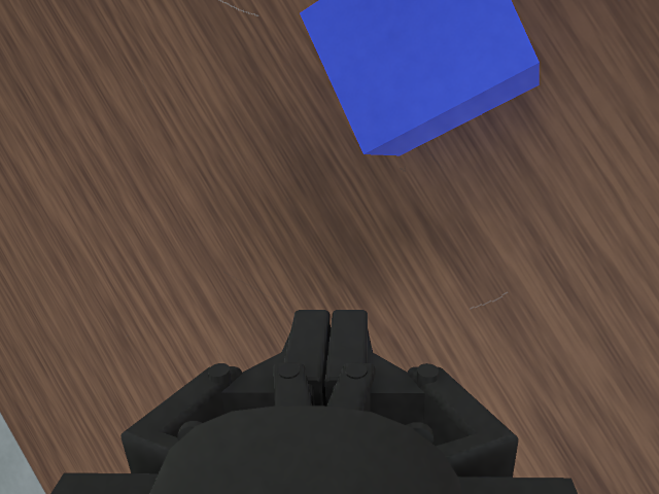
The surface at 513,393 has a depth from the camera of 18.2cm.
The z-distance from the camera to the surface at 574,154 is 16.4cm.
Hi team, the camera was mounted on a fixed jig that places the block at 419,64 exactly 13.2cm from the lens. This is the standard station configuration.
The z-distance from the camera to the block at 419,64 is 13.2cm.
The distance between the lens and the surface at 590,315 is 16.3cm.
